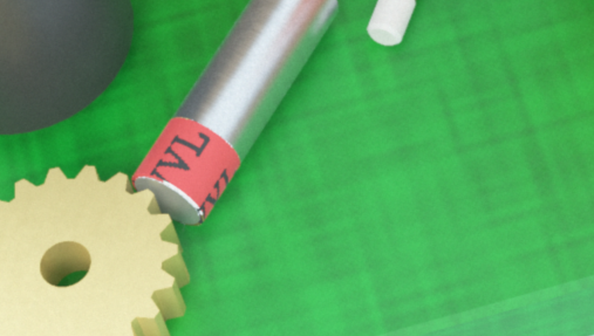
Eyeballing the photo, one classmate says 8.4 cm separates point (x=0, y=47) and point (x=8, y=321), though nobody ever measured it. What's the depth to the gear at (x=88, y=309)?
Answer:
Around 56.2 cm
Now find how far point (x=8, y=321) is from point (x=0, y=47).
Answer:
Around 6.7 cm
